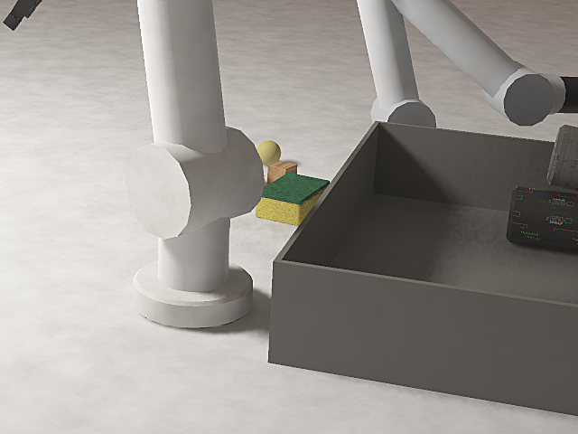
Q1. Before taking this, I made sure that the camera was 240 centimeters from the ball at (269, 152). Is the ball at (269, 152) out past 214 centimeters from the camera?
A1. Yep.

